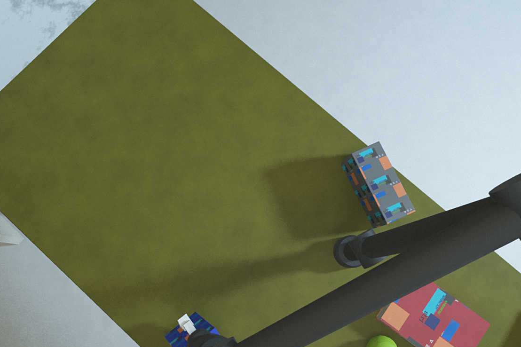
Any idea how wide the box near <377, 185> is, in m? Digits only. 0.094
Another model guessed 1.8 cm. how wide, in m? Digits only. 0.094
